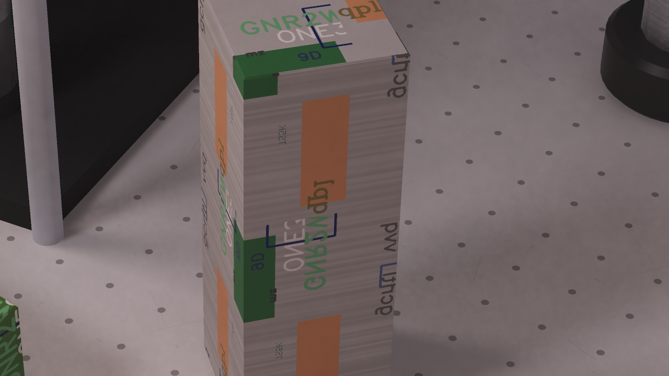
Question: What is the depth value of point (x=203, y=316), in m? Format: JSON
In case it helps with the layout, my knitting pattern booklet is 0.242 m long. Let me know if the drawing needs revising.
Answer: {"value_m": 0.905}

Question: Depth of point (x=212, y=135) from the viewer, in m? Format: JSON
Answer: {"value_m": 0.814}

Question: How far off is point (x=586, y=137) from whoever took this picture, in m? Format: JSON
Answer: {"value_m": 1.058}

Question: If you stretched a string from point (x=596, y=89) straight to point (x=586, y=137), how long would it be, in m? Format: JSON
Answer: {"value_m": 0.047}

